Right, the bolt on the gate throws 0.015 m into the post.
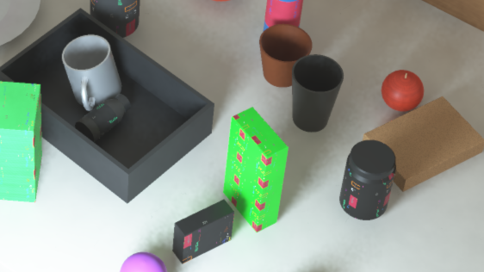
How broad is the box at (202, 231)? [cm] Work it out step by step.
Depth ≈ 239.4 cm
Endpoints: (173, 245), (233, 216)
Size in the image = √((233 − 173)² + (245 − 216)²) = 67 px
Focal length ≈ 1590 px
True size = depth × size in the image ÷ focal length = 239.4 × 67 ÷ 1590 = 10.1 cm
